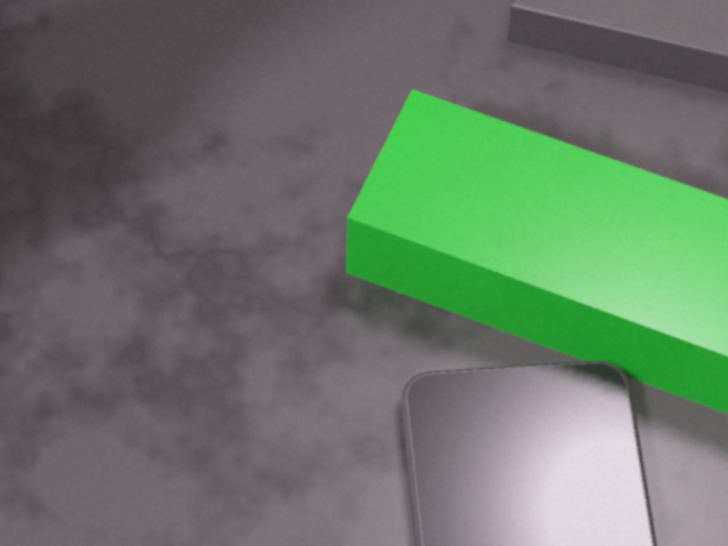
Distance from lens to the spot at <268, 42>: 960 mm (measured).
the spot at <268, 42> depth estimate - 960 mm.
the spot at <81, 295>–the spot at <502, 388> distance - 161 mm.
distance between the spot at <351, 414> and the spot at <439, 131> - 110 mm.
